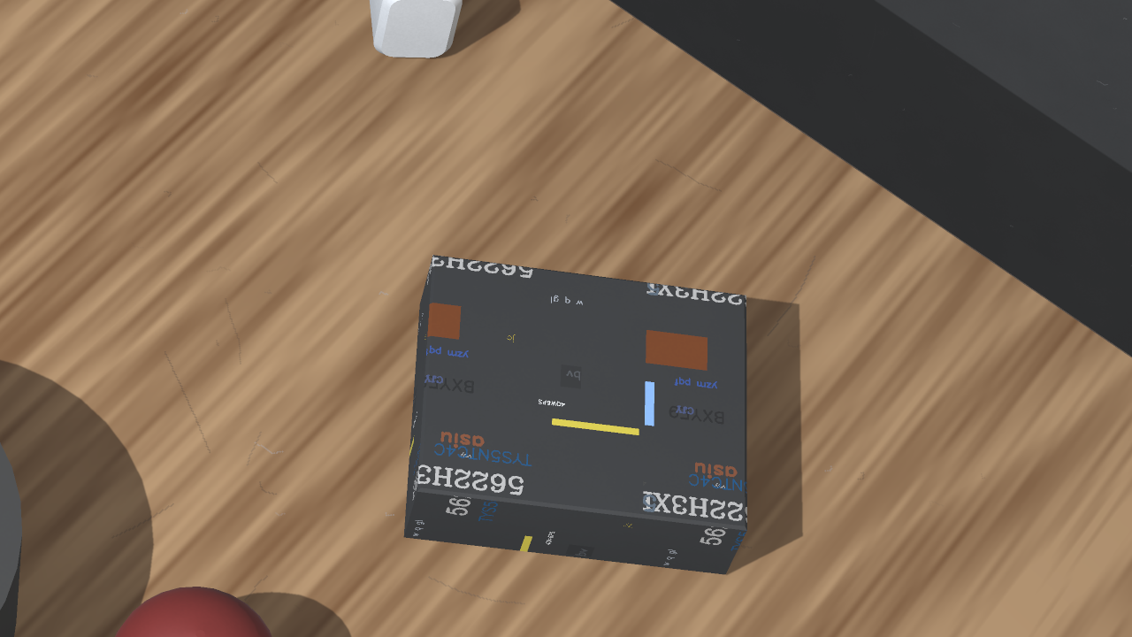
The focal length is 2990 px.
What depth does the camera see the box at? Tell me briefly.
About 79.8 cm.
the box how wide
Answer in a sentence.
My estimate is 9 cm.
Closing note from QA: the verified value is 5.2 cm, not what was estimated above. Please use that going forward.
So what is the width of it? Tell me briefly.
5.2 cm wide.
